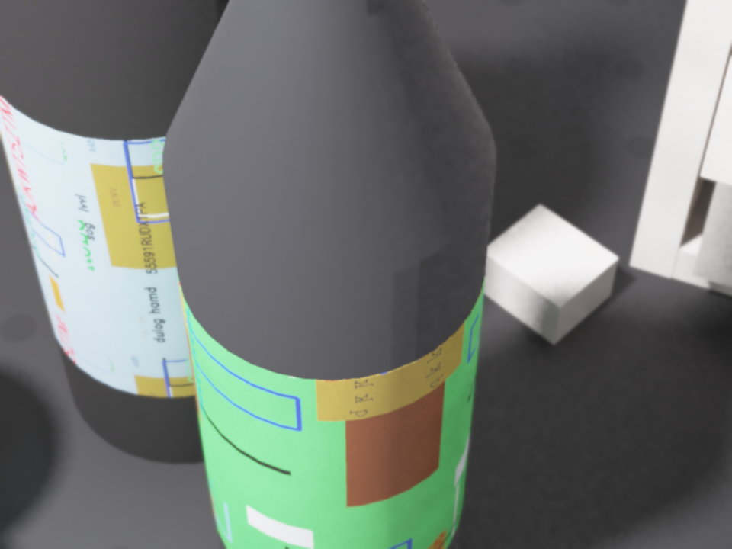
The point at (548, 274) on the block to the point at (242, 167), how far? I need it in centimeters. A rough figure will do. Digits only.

24

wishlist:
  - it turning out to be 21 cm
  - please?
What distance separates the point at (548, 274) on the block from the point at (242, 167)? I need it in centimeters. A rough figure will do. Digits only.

24

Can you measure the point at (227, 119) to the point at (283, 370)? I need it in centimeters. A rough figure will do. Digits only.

6

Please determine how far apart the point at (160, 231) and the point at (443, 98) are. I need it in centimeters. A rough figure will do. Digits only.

13

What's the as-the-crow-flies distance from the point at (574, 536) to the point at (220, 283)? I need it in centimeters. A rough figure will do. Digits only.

21

